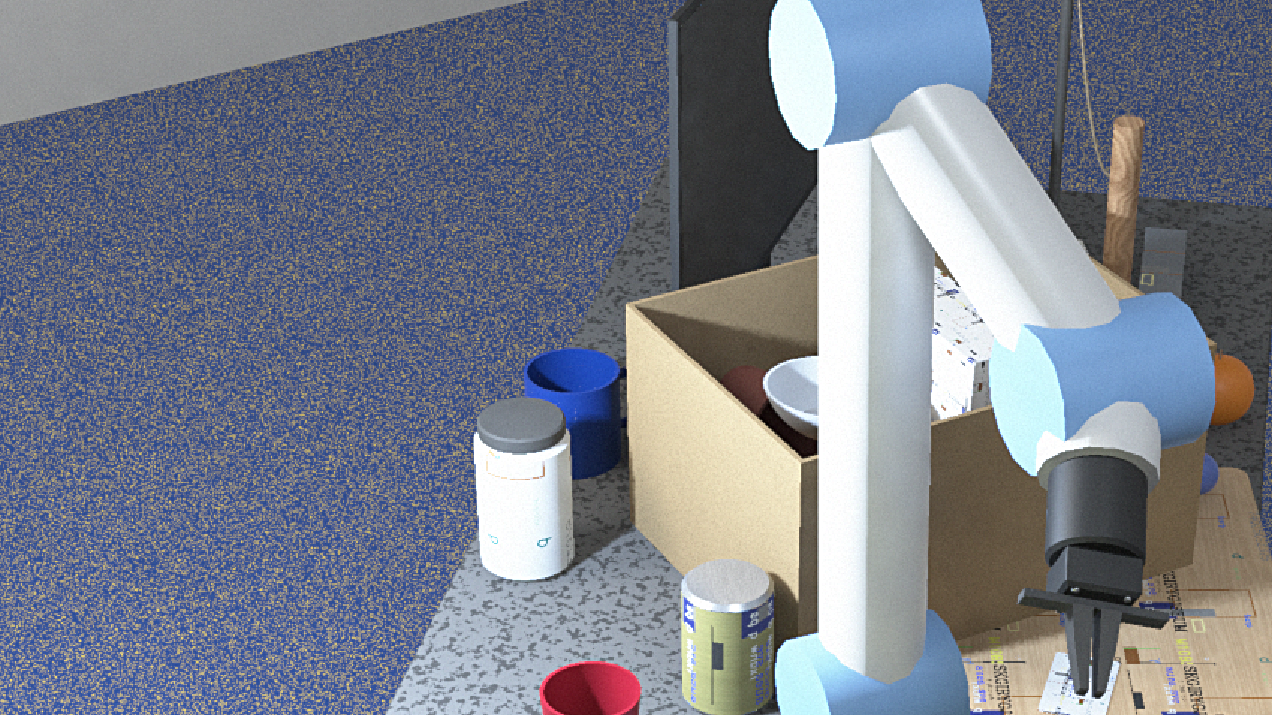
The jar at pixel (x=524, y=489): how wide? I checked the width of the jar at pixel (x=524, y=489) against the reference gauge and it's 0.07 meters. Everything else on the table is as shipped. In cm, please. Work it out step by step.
Physical size = 7.0 cm (as stated)
There's nothing to calculate: the width is 7.0 cm.
